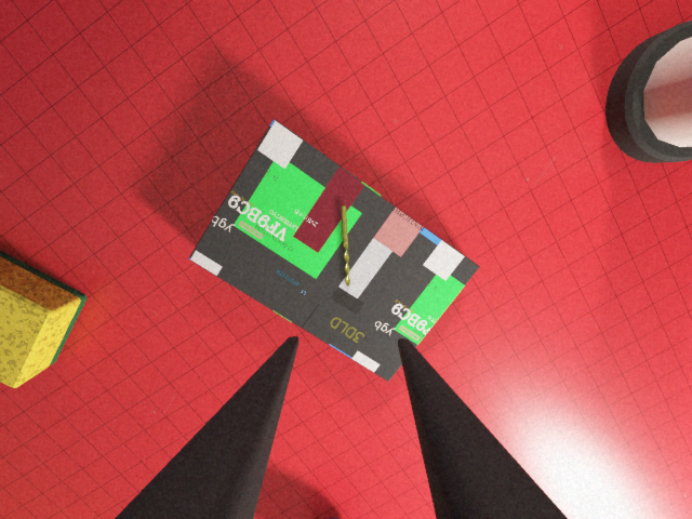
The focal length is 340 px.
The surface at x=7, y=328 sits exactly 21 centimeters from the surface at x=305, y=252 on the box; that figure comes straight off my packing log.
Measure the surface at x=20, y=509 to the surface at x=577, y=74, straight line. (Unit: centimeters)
Straight line: 59.1 centimetres.
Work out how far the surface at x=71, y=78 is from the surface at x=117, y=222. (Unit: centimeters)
10 centimetres
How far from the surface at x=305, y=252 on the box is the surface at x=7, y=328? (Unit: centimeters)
Using the given value, 21 centimetres.
